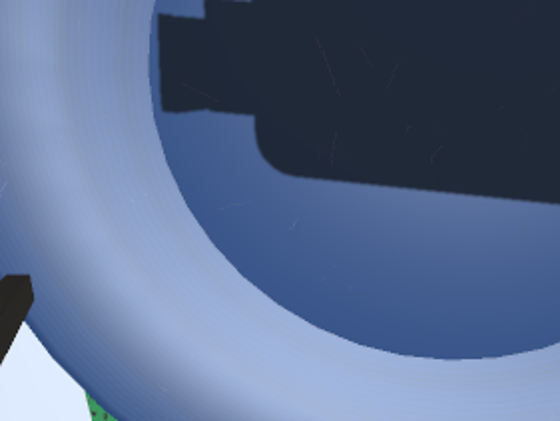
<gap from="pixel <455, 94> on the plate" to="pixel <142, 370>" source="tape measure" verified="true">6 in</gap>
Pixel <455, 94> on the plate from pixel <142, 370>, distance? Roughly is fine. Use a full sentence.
The segment joining pixel <455, 94> on the plate and pixel <142, 370> has a length of 6 in.

